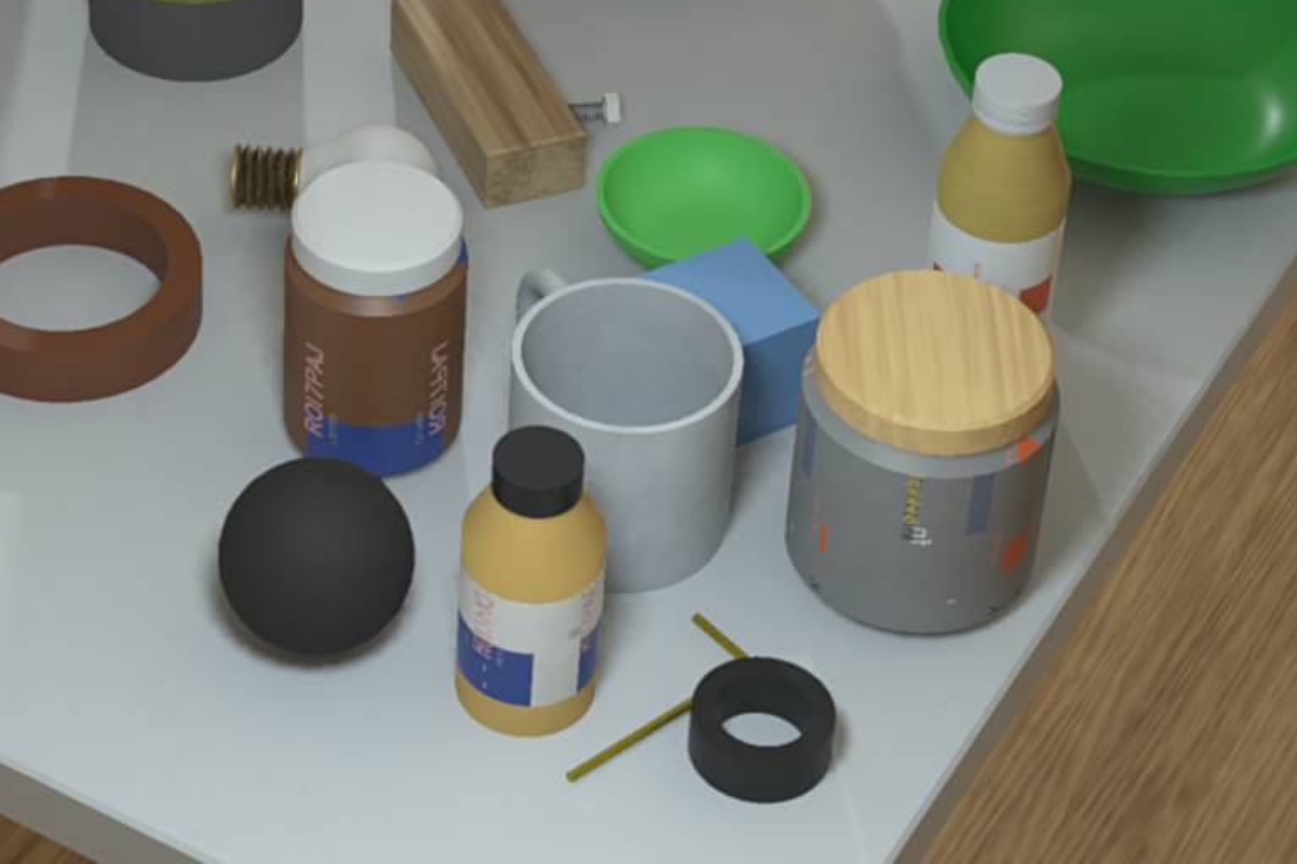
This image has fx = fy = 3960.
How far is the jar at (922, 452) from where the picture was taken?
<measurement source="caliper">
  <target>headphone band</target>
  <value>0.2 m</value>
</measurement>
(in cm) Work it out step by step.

Real size ≈ 12.3 cm
Edges: (892, 627), (950, 272)
Size in the image = sqrt((950 - 892)^2 + (627 - 272)^2) = 360 px
Distance = focal length * real size / size in the image = 3960 * 12.3 / 360 = 135.3 cm
